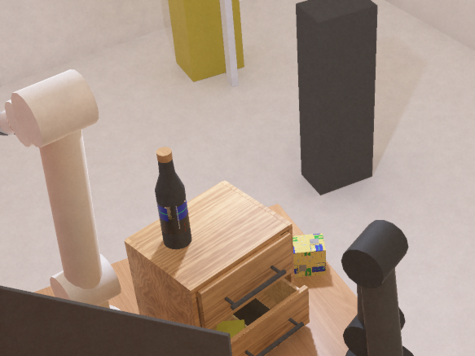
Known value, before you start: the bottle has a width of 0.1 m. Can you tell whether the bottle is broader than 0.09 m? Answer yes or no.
yes
